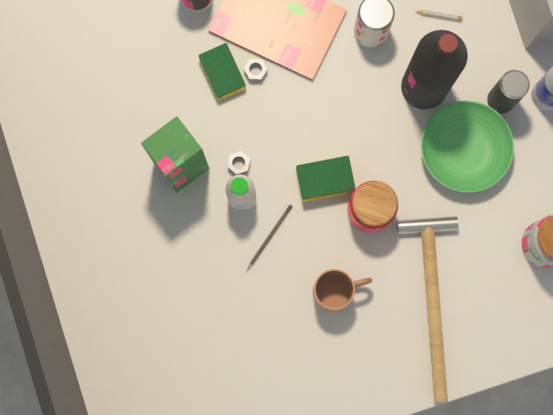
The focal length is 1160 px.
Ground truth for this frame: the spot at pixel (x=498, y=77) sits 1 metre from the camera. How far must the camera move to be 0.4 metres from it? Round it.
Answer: 0.6 metres.
